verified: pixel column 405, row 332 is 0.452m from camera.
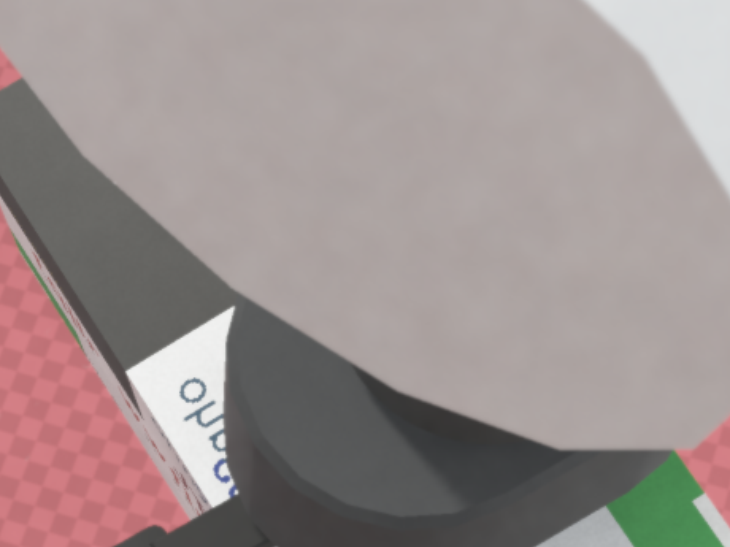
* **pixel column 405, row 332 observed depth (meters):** 0.452
